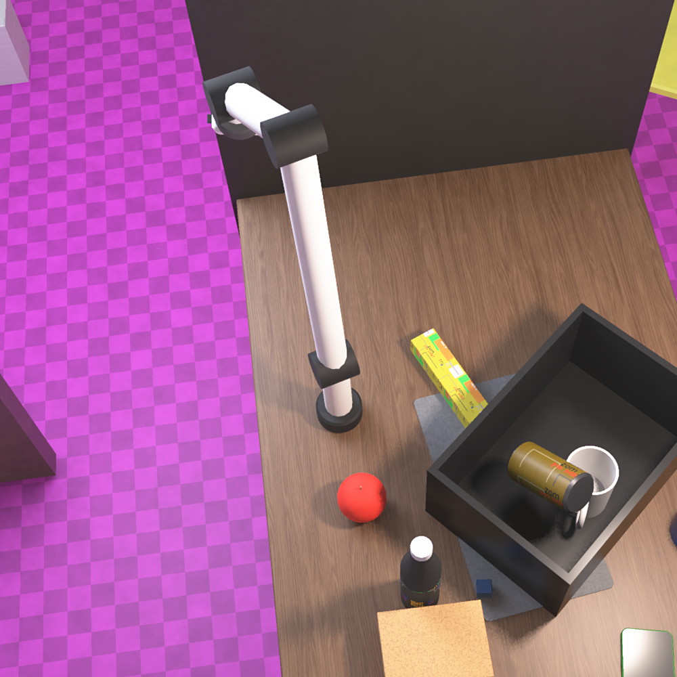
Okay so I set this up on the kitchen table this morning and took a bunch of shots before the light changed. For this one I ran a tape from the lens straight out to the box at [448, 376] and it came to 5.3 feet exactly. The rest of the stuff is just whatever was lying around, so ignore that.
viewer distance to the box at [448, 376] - 5.3 feet
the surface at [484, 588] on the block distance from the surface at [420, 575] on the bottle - 0.5 feet
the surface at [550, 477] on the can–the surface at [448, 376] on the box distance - 0.8 feet
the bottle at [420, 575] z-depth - 4.5 feet
